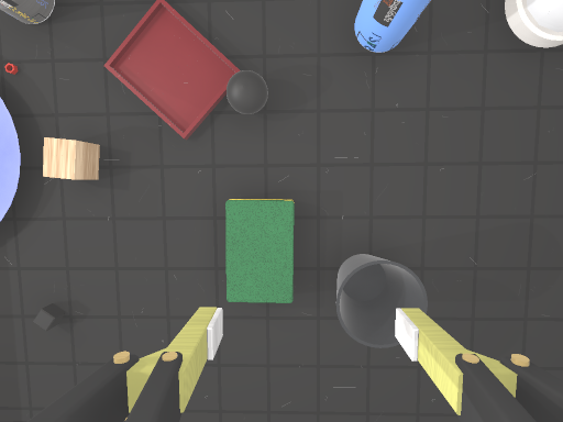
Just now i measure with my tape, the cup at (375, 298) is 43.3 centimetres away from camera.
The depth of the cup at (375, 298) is 43.3 centimetres.
